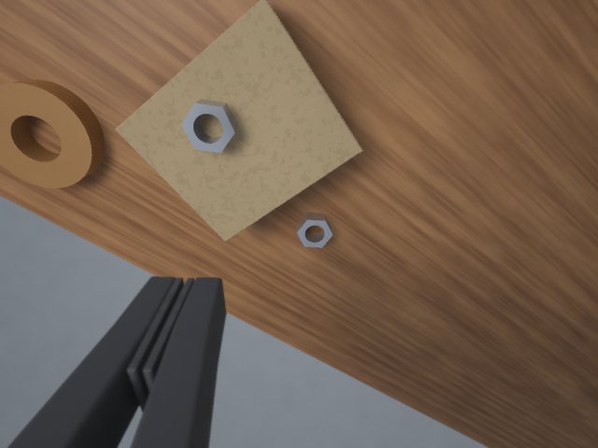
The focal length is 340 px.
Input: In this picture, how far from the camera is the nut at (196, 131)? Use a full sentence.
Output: The range from the camera to the nut at (196, 131) is 19.2 centimetres.
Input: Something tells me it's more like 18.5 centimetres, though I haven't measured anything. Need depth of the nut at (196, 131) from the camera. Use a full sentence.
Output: In camera coordinates, the nut at (196, 131) has a depth of 19.2 centimetres.
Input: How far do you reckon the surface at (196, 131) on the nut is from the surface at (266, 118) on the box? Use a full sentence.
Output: The distance from the surface at (196, 131) on the nut to the surface at (266, 118) on the box is 4.1 centimetres.
